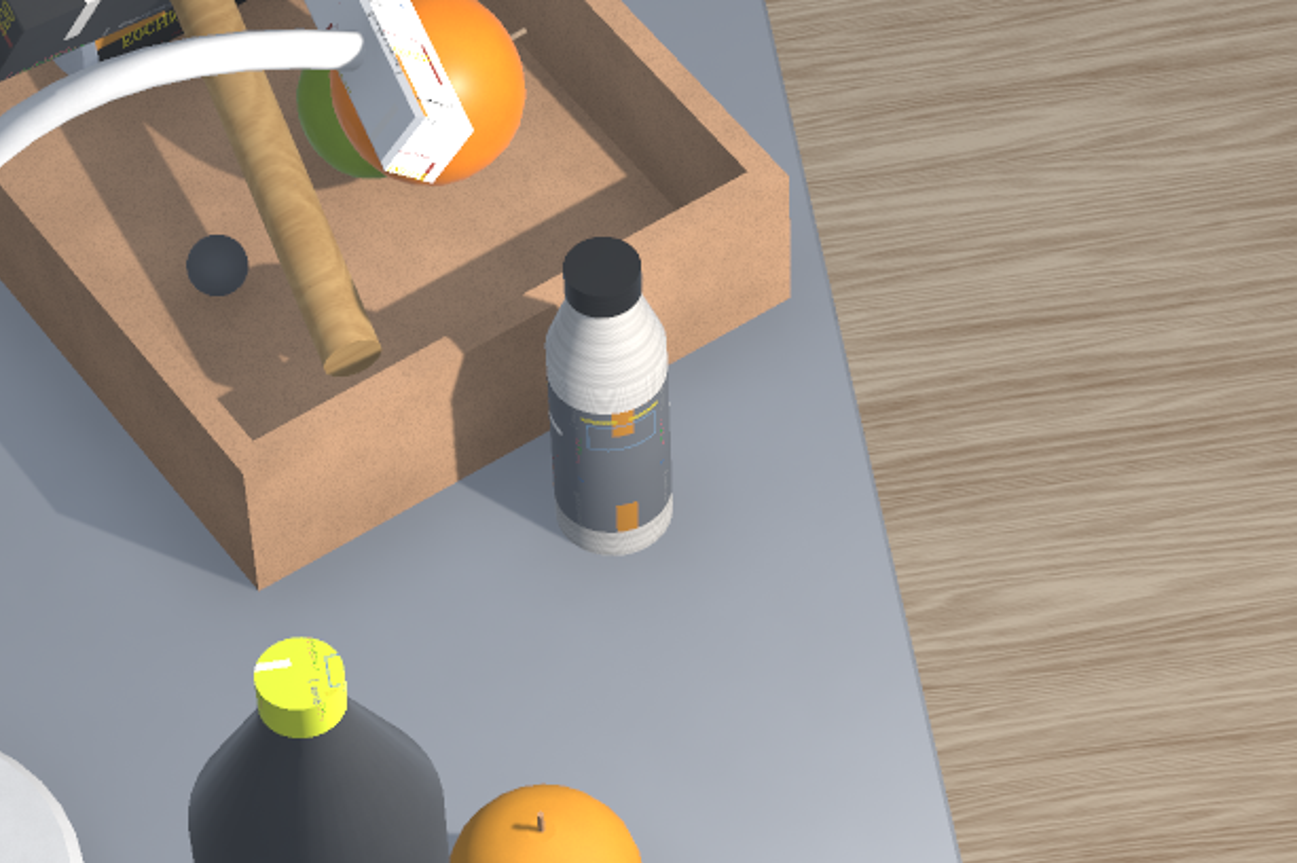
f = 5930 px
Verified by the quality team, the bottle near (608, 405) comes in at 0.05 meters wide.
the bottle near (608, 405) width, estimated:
0.05 meters
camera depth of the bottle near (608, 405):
2.5 meters
